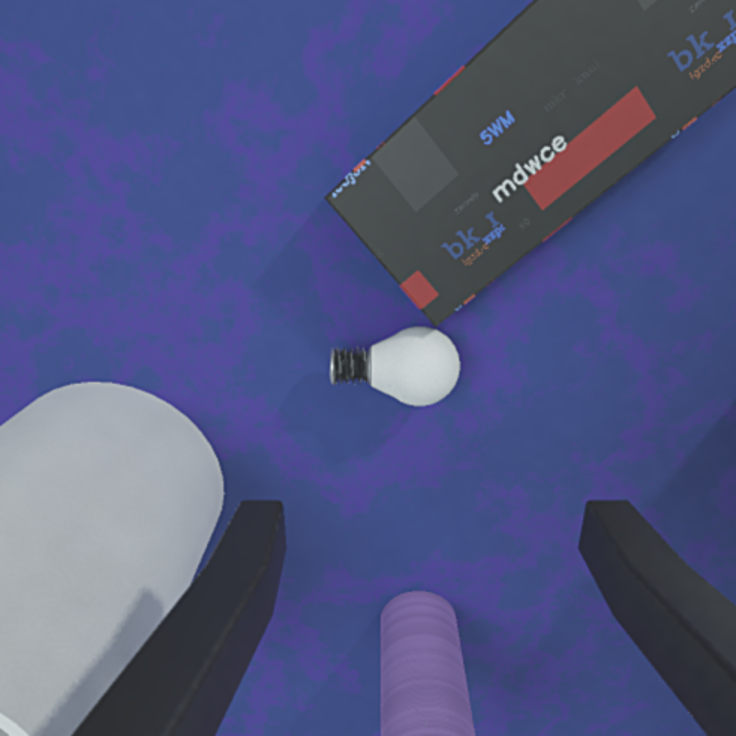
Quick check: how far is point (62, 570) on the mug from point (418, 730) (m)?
0.112 m
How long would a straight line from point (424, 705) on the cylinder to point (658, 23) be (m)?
0.192 m
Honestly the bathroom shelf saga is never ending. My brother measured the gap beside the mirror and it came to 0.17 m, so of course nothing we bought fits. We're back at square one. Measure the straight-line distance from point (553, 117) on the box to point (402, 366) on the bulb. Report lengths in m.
0.072 m
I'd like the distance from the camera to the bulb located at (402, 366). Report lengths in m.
0.156 m
